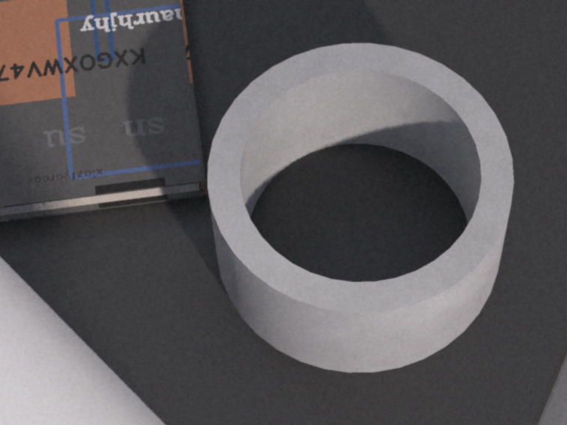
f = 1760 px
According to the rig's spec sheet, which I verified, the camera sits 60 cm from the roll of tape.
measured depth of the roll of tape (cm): 60
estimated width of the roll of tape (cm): 9
